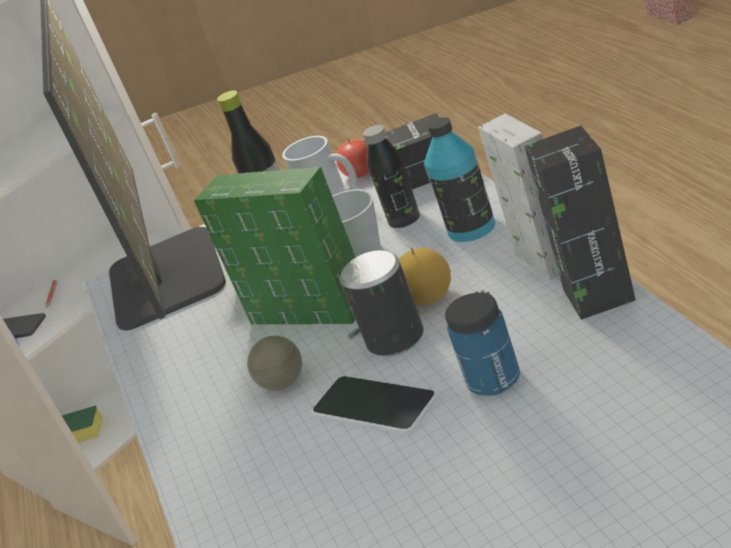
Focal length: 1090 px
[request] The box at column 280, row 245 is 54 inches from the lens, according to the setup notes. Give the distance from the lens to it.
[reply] 54 inches.
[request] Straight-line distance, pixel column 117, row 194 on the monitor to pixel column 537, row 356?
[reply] 23.9 inches.
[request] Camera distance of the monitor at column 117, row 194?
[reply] 57.5 inches.
